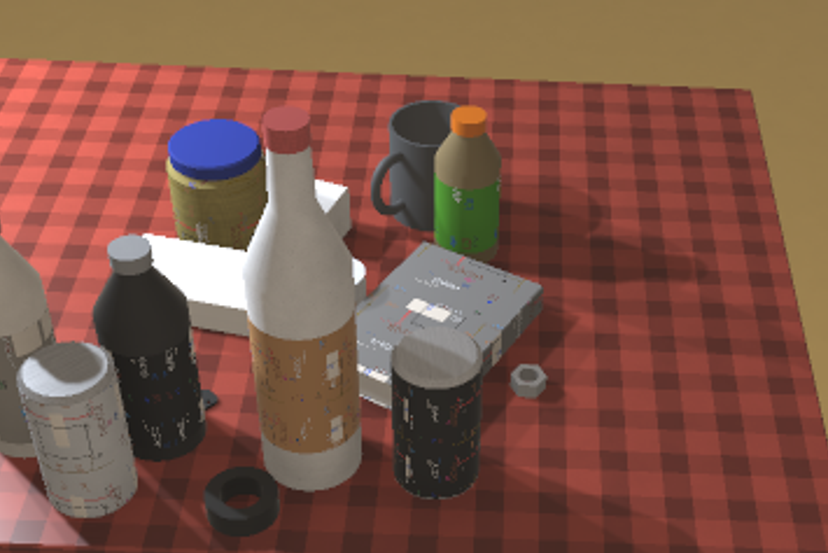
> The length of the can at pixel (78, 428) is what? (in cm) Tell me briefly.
The overall length of the can at pixel (78, 428) works out to 13.2 cm.
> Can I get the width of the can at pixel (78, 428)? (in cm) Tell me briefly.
The width across the can at pixel (78, 428) works out to 6.3 cm.
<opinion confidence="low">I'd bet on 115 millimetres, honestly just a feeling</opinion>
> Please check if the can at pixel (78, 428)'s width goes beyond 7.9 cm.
no
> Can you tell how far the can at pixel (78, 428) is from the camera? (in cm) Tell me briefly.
The can at pixel (78, 428) has a depth from the camera of 95.5 cm.
